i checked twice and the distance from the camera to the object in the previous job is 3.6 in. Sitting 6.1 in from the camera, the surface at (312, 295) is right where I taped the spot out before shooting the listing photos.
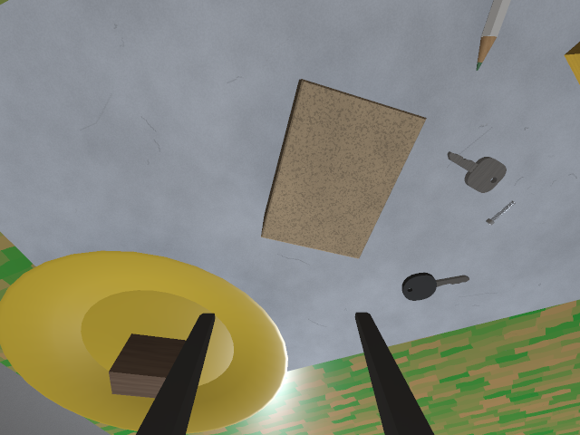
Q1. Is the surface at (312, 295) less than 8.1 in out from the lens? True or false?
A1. true

